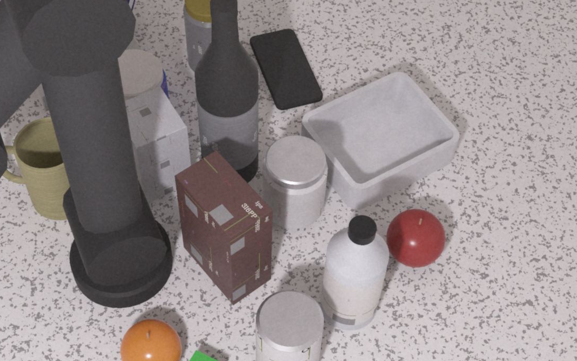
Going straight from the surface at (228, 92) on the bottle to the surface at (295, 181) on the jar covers 0.13 metres.
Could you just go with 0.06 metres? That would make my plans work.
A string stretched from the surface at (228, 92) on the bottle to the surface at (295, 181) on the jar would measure 0.13 metres.
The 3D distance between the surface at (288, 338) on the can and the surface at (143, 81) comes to 0.41 metres.
